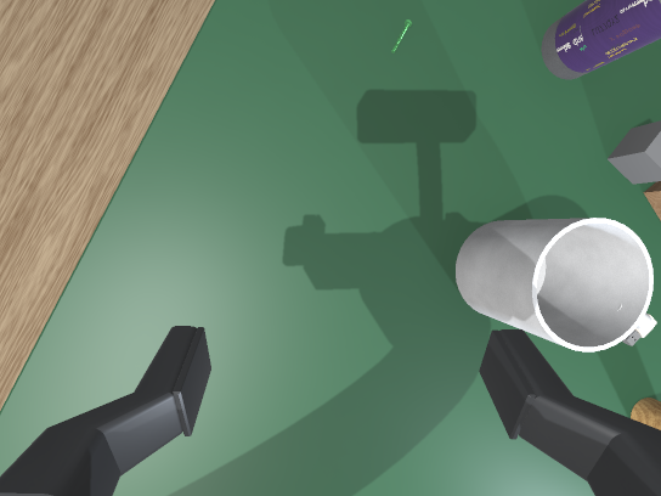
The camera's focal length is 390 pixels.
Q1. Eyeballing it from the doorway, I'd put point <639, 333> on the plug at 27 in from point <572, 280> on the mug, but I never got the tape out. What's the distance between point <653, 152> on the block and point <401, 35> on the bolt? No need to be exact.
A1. 8 in

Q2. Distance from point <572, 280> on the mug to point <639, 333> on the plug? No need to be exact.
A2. 4 in

